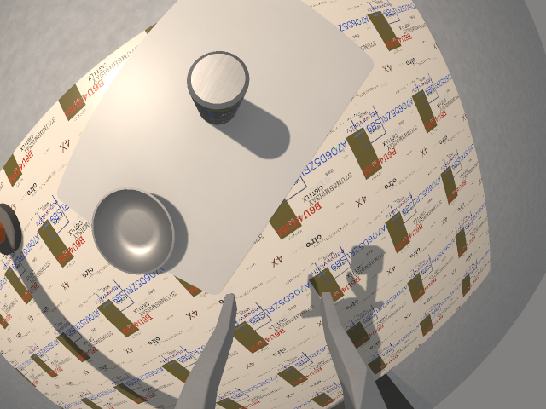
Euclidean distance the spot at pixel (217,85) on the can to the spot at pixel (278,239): 25 cm
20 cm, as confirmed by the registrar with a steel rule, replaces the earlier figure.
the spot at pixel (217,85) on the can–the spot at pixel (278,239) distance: 20 cm
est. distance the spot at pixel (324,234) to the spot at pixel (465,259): 36 cm
